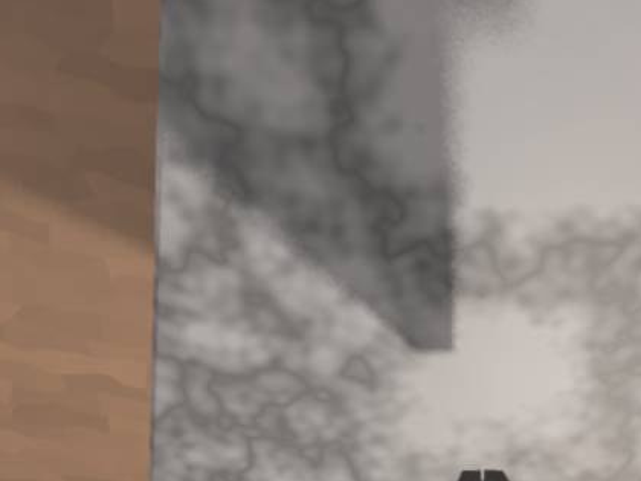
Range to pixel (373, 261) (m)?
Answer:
0.14 m
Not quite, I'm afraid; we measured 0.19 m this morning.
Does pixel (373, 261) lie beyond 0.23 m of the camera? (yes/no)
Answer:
No
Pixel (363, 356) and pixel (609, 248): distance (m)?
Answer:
0.09 m
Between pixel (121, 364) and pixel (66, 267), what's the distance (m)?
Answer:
0.3 m
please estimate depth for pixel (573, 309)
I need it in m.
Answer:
0.19 m
